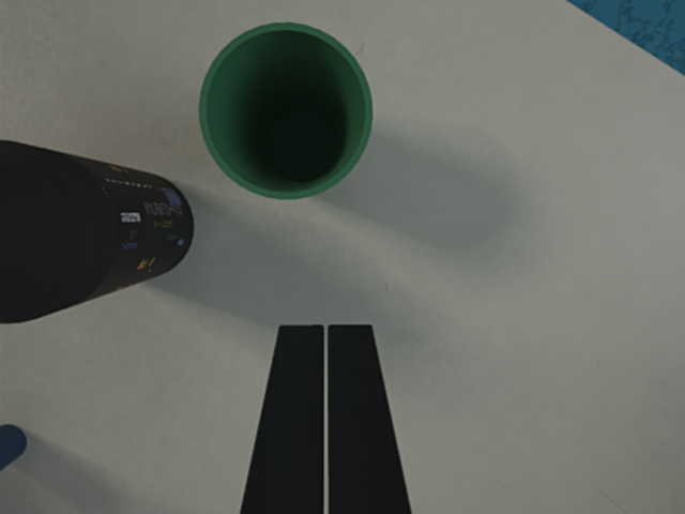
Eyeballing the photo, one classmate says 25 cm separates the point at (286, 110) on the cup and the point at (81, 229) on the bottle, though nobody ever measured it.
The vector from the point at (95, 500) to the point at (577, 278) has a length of 34 cm.
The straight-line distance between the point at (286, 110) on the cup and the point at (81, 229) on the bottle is 15 cm.
